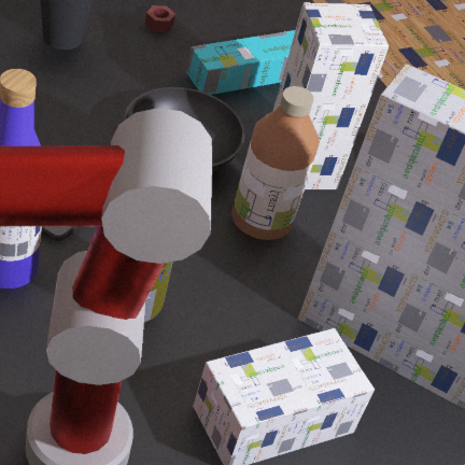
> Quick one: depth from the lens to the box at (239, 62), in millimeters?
1274
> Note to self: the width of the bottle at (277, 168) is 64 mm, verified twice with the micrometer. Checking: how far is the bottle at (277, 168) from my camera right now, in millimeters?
1063
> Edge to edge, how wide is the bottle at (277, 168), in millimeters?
64
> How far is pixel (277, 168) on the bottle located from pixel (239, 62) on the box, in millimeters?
254
